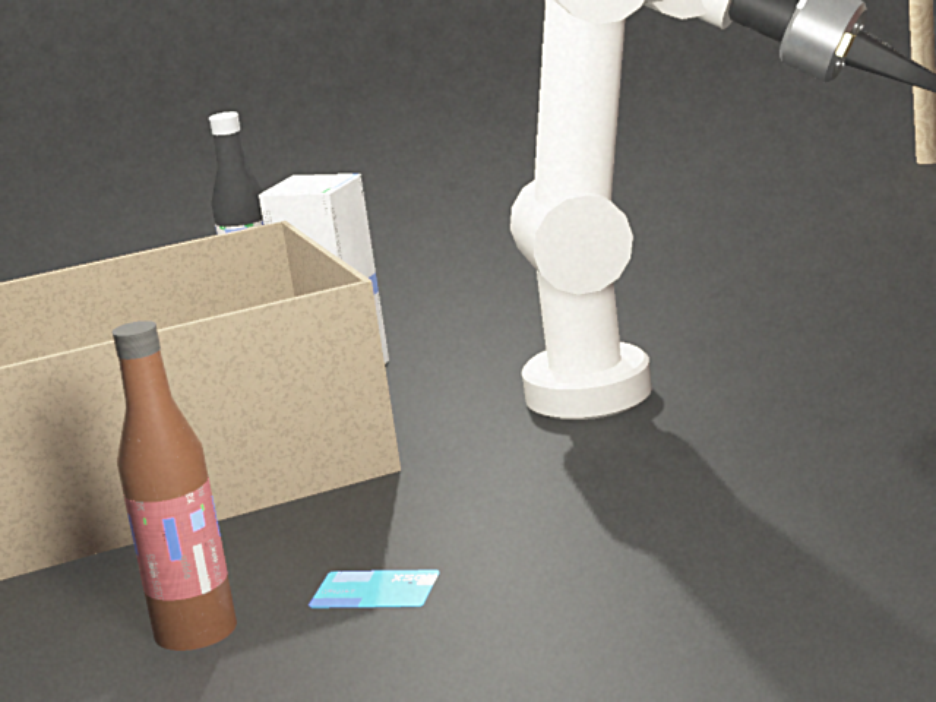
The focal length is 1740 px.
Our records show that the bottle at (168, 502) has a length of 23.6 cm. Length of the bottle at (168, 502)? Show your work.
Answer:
True size = 23.6 cm (from the question)
So the length is 23.6 cm.
